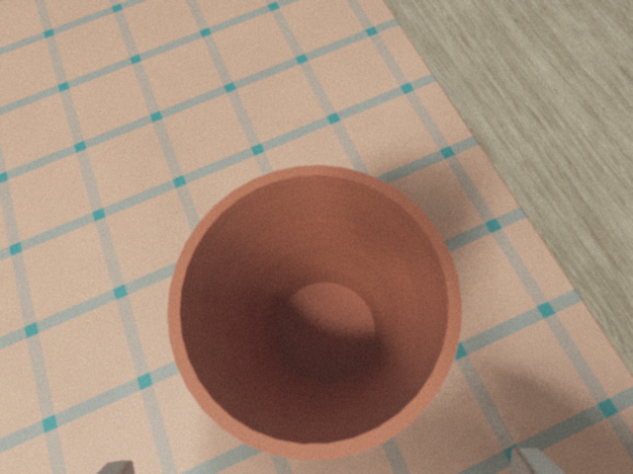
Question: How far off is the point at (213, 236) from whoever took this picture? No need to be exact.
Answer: The depth is 11 cm.

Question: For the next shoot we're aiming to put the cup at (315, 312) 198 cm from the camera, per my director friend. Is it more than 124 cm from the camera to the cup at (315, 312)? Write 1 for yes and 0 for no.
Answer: 0

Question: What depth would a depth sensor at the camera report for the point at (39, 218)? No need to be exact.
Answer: I'd say 21 cm.

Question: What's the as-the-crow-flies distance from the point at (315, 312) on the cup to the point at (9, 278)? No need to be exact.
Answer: I'd say 15 cm.

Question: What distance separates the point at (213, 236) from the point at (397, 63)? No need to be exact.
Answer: 17 cm

